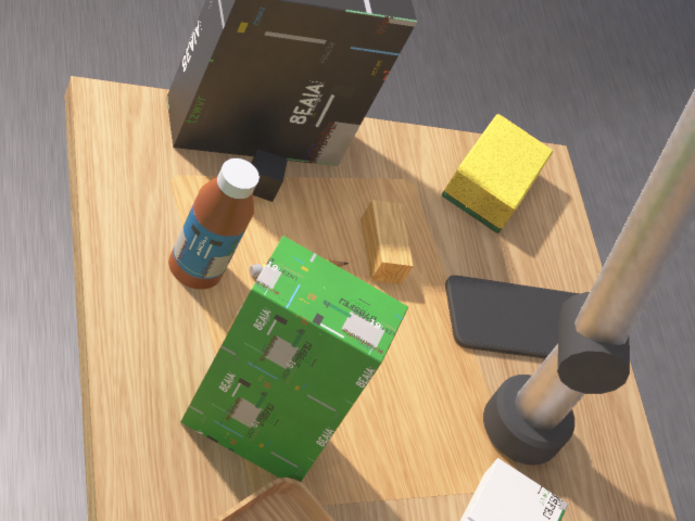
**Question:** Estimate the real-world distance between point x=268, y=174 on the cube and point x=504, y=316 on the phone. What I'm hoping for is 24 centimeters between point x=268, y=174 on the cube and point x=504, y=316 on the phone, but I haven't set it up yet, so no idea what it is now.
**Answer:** about 24.4 centimeters

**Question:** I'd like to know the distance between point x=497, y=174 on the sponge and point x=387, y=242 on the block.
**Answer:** about 15 centimeters

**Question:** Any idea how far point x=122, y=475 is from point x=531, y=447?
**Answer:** about 34 centimeters

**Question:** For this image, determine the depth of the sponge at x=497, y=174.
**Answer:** about 146 centimeters

